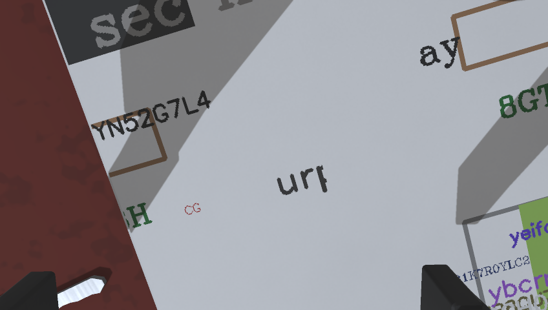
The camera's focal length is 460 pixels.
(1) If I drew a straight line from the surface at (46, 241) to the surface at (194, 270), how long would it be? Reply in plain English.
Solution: Approximately 5.9 centimeters.
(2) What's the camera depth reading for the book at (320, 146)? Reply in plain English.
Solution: Somewhere near 13.8 centimeters.
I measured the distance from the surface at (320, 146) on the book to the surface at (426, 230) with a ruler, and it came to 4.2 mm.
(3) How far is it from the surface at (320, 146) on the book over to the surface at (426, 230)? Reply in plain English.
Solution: About 4.2 centimeters, going by the photo. Is 4.2 mm a typo?
